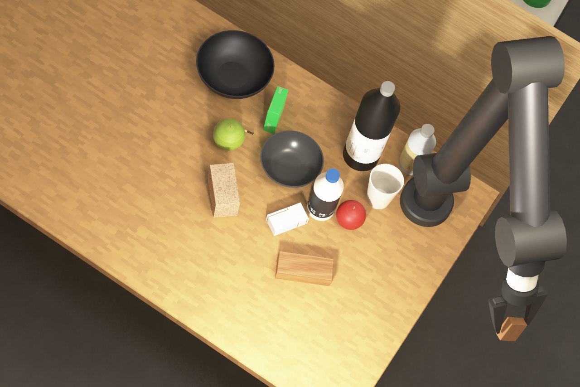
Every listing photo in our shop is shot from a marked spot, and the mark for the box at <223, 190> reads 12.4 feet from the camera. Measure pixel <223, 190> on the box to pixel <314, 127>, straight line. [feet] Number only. 1.4
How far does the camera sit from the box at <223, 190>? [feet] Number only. 12.4
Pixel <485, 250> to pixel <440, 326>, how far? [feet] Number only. 1.3
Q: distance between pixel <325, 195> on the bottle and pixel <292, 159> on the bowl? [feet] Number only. 0.9
